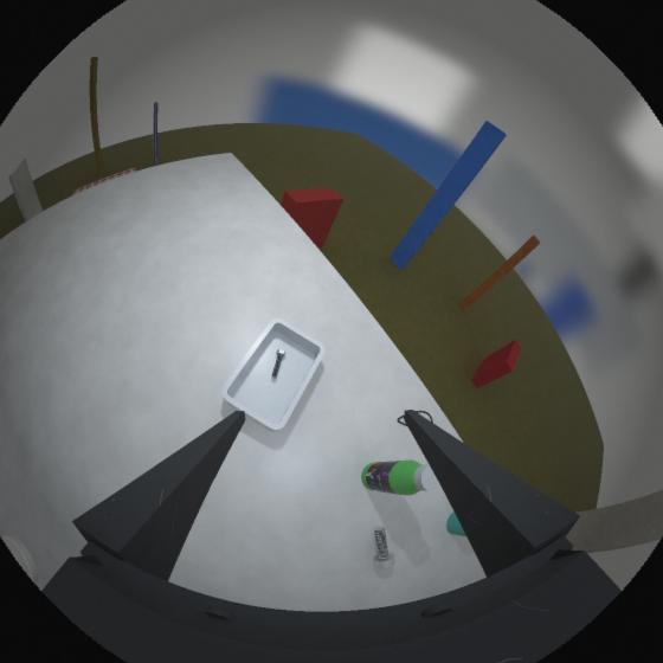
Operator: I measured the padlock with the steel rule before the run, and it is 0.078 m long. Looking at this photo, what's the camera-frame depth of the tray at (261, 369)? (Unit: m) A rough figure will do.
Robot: 0.34
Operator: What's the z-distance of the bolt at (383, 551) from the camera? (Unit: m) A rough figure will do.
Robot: 0.24
